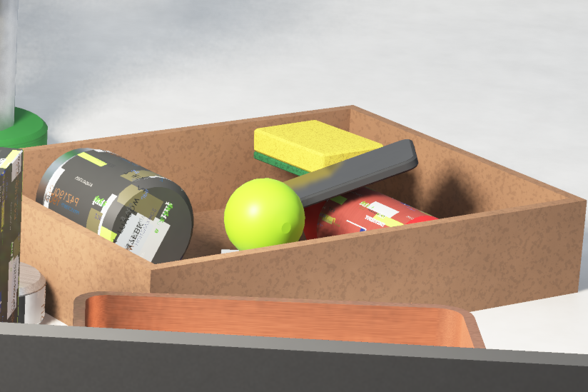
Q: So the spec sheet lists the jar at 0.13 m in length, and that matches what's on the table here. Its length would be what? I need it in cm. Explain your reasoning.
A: Real span ≈ 13.0 cm (your figure)
So the length is 13.0 cm.
